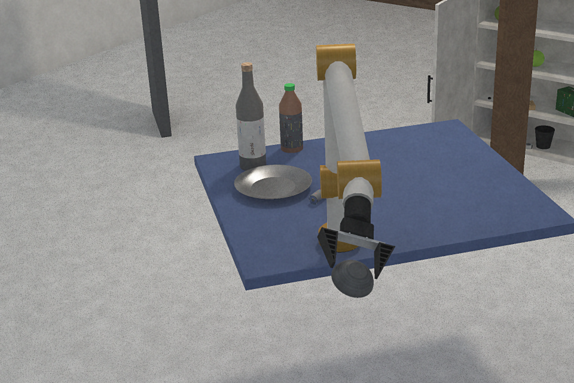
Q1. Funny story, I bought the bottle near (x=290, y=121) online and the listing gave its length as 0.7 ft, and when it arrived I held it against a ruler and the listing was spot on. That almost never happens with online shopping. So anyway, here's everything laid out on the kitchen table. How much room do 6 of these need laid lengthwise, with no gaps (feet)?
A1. 4.2 ft

